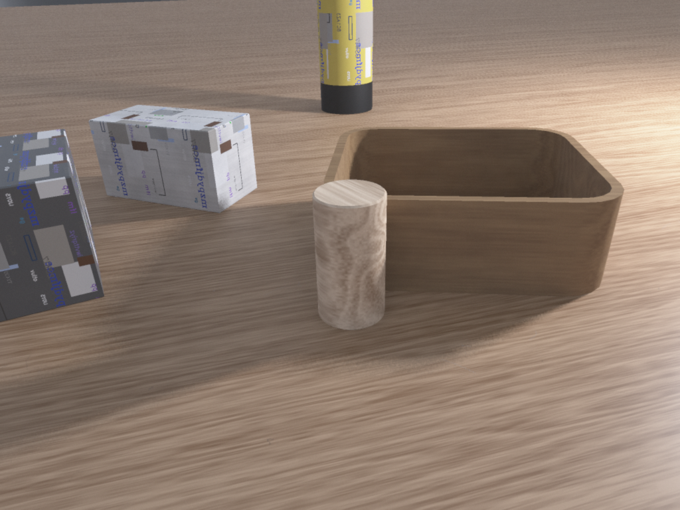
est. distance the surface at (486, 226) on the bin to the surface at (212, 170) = 9 inches.
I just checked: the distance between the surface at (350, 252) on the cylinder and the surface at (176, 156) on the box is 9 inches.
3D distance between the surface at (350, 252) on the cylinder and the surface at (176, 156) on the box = 9 inches.
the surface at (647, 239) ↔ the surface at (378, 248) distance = 9 inches.
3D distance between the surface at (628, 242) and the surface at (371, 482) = 11 inches.
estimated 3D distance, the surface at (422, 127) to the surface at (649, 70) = 30 inches.
